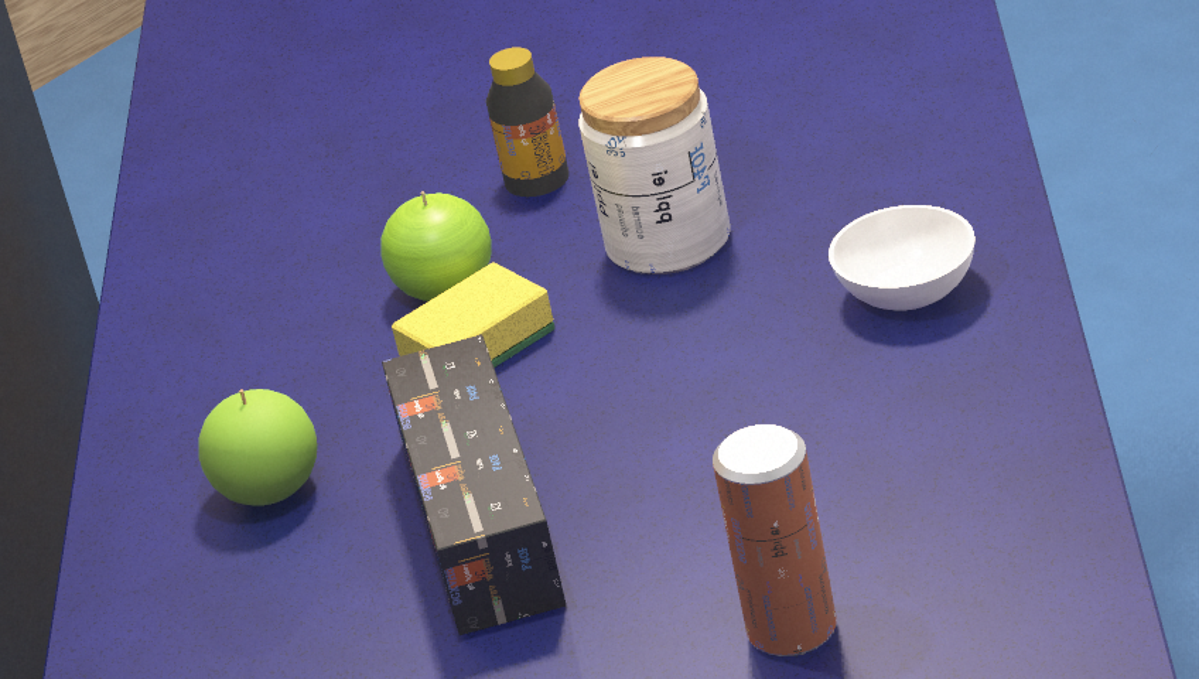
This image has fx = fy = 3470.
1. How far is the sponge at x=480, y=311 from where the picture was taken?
The depth of the sponge at x=480, y=311 is 230 centimetres.
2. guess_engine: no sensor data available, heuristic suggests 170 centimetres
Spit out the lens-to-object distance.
The sponge at x=480, y=311 has a depth from the camera of 230 centimetres.
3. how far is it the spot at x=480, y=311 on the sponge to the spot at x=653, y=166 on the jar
The 3D distance between the spot at x=480, y=311 on the sponge and the spot at x=653, y=166 on the jar comes to 15 centimetres.
